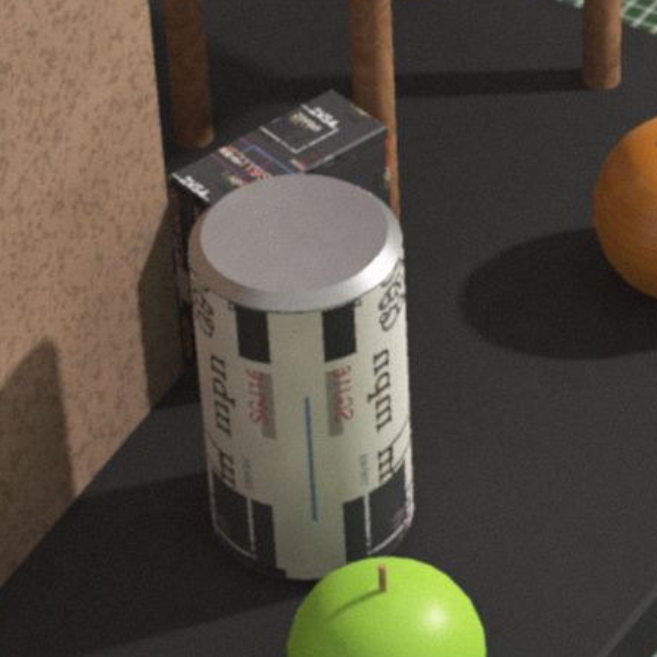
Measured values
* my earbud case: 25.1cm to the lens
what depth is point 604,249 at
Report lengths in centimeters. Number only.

121.4

